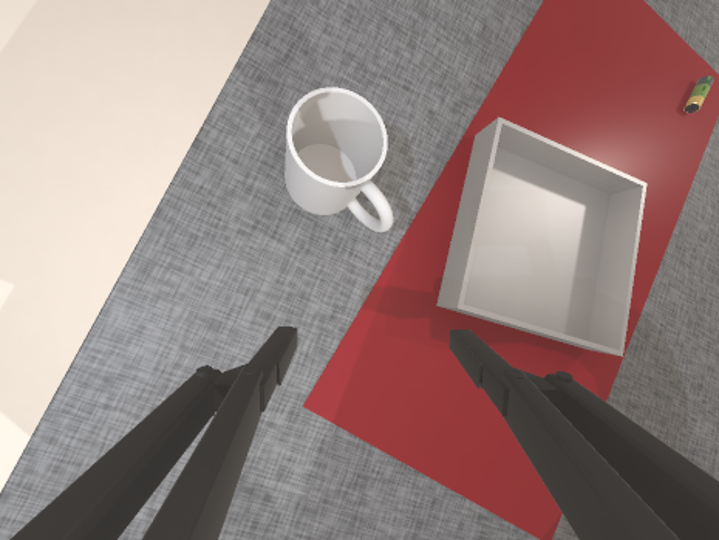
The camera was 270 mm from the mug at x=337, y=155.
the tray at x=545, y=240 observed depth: 322 mm.
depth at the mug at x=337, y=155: 270 mm.
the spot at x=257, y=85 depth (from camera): 259 mm.
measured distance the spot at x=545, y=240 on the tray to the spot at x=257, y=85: 316 mm.
